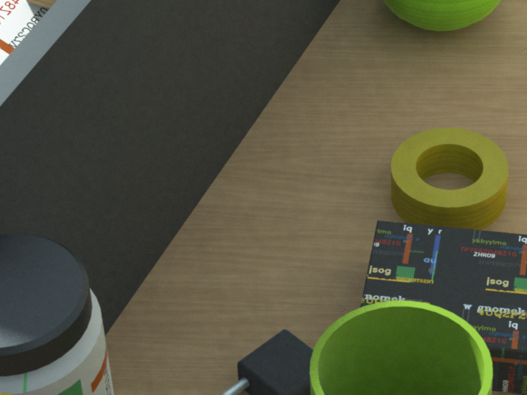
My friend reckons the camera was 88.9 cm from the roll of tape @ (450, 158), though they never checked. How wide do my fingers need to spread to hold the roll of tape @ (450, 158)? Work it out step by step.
Depth ≈ 85.9 cm
Endpoints: (391, 171), (507, 182)
Span in the image = √((507 - 391)² + (182 - 171)²) = 117 px
Focal length ≈ 1830 px
Real span = depth × span in the image / focal length = 85.9 × 117 / 1830 = 5.5 cm
